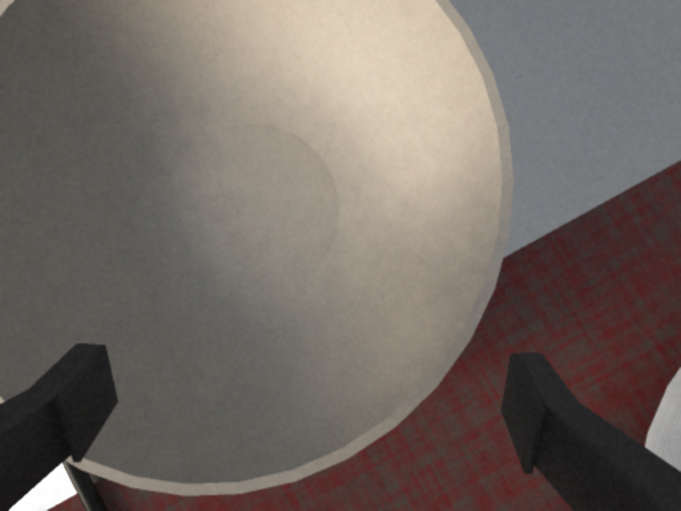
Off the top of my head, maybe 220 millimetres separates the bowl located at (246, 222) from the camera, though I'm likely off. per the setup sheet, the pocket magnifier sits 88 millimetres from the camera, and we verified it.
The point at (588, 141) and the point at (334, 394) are 130 millimetres apart.
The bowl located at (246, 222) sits 193 millimetres from the camera.
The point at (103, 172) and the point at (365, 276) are 105 millimetres apart.
